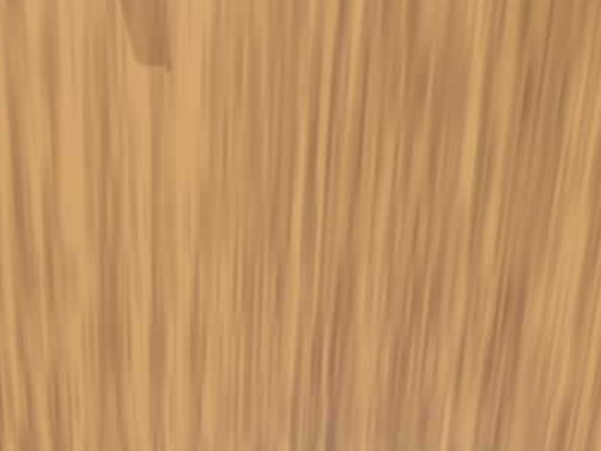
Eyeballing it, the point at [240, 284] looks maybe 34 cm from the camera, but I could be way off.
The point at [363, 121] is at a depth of 13.5 cm.
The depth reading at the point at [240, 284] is 14.4 cm.
